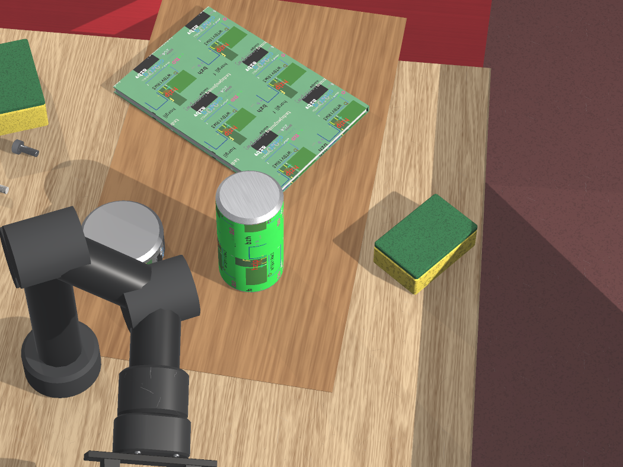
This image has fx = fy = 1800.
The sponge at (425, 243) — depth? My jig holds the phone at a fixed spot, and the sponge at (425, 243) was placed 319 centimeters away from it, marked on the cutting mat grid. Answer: 319 centimeters
